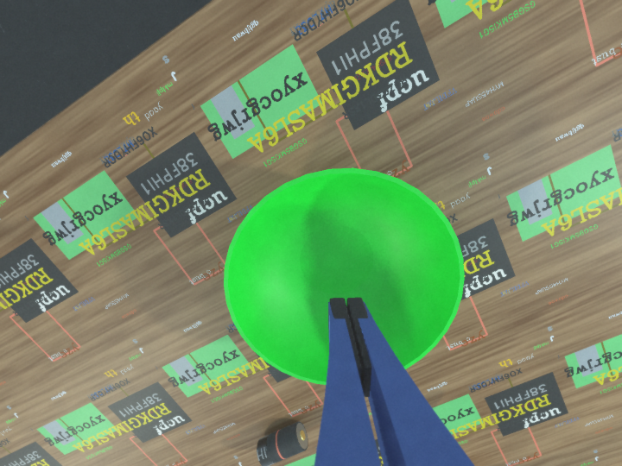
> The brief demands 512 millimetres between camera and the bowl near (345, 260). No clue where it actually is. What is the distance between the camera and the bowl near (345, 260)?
233 millimetres
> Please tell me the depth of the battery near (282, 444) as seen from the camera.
271 millimetres
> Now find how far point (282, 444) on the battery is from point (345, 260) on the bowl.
210 millimetres
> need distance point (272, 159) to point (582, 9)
245 millimetres
